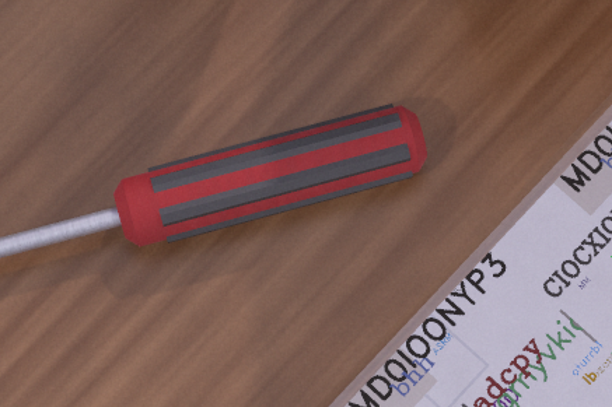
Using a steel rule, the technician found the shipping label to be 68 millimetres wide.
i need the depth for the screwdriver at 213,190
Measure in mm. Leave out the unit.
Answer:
560
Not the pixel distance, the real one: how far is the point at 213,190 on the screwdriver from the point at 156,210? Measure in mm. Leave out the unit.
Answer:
15
